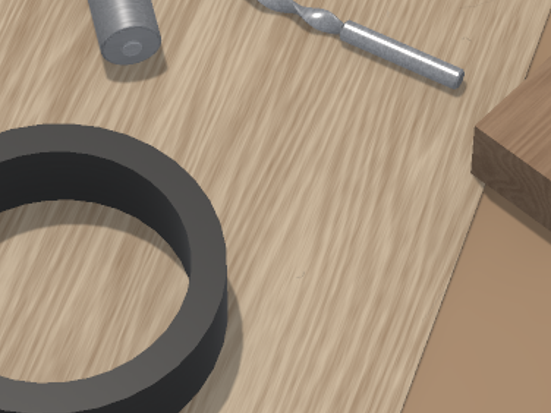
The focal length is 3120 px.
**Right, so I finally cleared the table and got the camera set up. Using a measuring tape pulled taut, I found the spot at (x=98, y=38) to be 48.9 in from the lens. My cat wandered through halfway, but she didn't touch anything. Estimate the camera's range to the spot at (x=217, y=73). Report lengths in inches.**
Depth: 49.2 in.

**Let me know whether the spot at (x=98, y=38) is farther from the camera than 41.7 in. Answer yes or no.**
Yes

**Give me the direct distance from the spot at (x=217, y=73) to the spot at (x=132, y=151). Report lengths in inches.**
3 in

